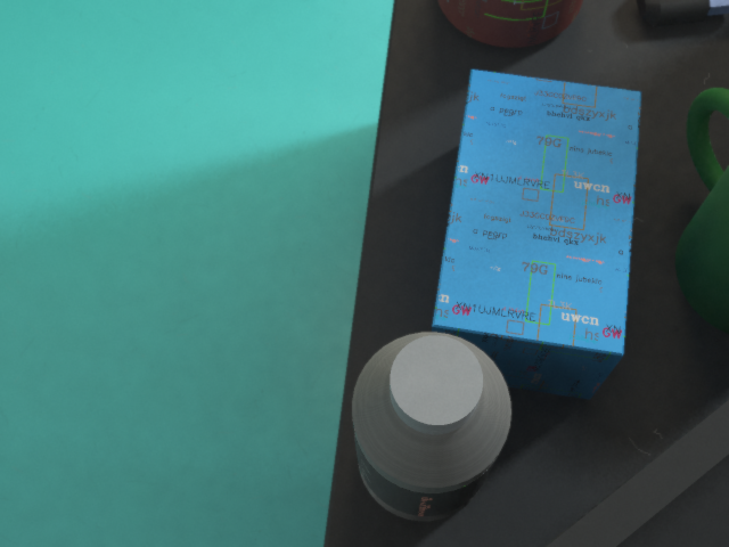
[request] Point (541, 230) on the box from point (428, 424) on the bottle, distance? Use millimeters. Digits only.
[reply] 116
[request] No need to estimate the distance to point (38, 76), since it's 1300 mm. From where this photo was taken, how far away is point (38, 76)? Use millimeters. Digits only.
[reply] 1300
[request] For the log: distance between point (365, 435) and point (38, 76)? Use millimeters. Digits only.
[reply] 1119
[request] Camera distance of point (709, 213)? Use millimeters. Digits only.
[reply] 392
